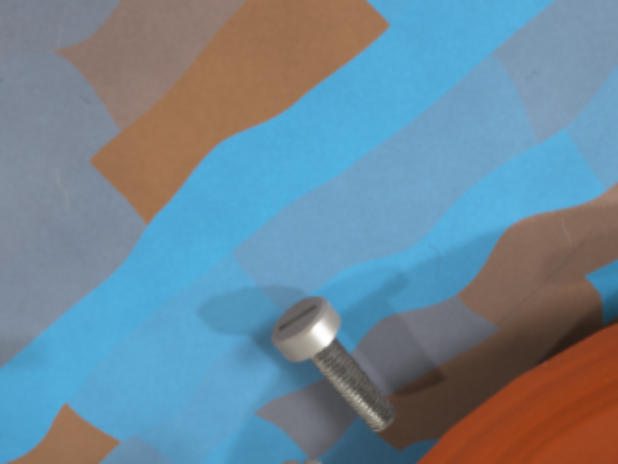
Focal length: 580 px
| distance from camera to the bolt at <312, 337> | 4.7 inches. |
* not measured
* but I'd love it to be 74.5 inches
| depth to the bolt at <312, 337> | 4.7 inches. |
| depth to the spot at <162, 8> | 4.3 inches. |
